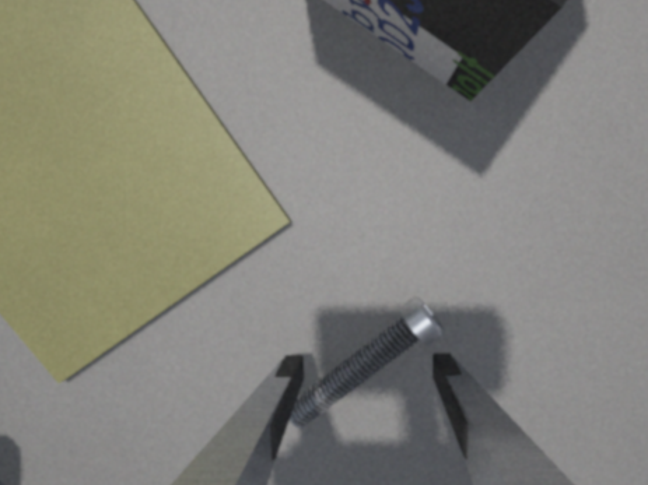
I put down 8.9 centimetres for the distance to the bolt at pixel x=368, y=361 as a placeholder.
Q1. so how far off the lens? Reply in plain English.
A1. 11.3 centimetres or so.

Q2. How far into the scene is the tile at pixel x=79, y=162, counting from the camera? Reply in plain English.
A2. It's 12.8 centimetres away.

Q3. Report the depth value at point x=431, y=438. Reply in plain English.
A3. 12.5 centimetres from the camera.

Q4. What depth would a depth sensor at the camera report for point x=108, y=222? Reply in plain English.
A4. 12.9 centimetres or so.

